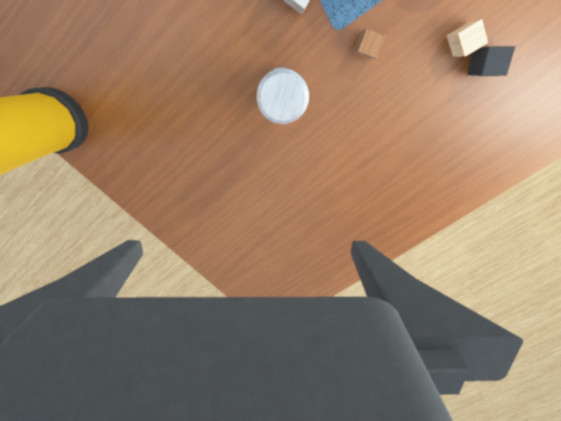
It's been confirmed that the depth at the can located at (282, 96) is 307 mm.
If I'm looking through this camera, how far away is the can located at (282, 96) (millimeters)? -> 307 mm
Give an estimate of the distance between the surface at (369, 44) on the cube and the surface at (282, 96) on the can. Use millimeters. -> 166 mm
